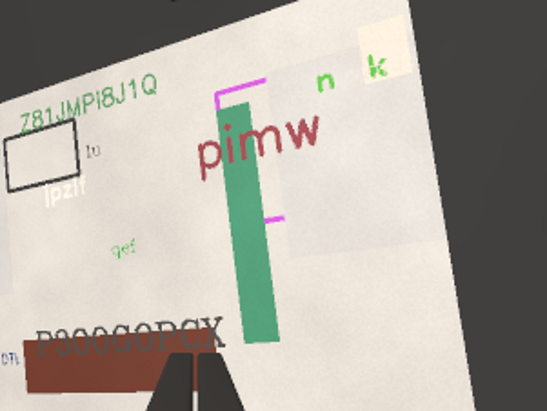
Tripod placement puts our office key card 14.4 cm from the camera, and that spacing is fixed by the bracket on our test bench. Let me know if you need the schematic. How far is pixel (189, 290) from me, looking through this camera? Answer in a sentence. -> The depth of pixel (189, 290) is 17.4 cm.
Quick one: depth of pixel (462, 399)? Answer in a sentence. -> Pixel (462, 399) sits 14.6 cm from the camera.
